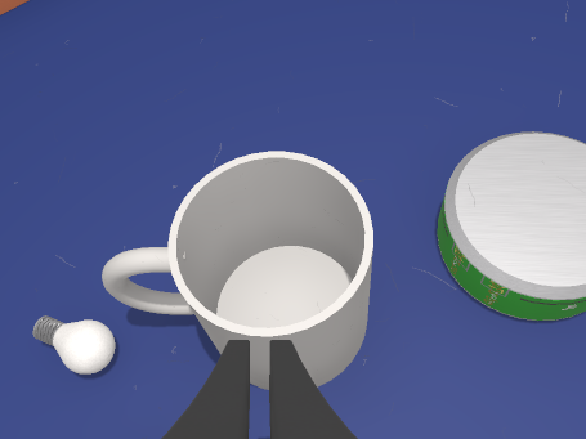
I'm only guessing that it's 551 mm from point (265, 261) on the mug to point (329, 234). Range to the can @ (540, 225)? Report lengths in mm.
around 269 mm

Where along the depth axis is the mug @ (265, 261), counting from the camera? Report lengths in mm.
around 305 mm

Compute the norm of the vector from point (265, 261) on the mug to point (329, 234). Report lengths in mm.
around 40 mm

